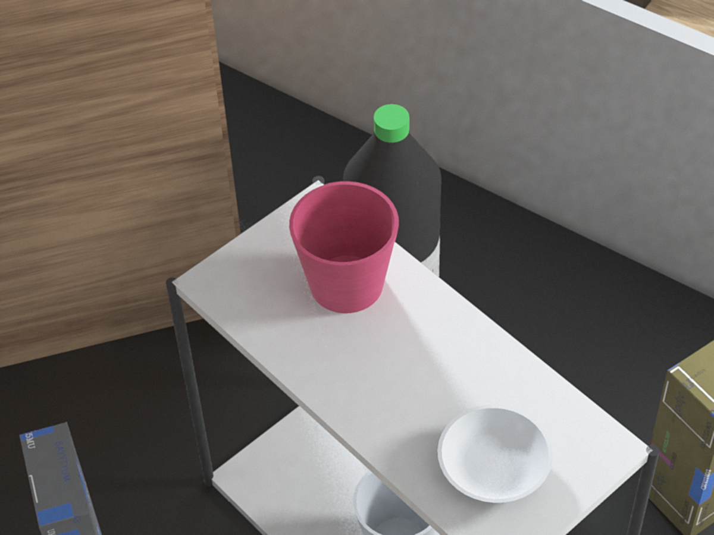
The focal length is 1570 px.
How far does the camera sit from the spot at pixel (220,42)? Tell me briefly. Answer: Roughly 1821 mm from the viewpoint.
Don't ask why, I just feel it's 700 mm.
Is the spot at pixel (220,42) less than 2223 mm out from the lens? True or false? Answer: true
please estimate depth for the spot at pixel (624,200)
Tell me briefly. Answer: 1590 mm from the camera.
